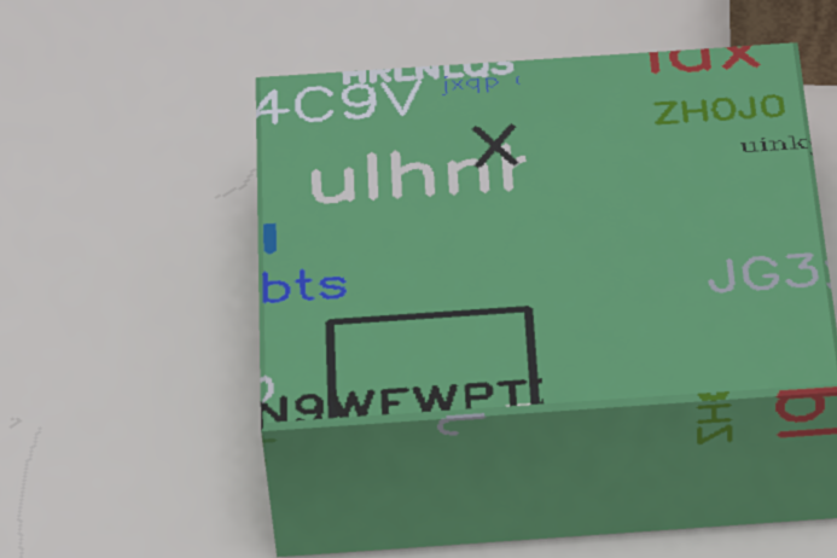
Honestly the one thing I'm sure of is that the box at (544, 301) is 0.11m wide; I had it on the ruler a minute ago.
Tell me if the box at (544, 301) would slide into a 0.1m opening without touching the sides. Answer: No.
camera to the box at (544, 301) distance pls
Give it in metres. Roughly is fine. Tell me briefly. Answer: Depth: 0.9m.
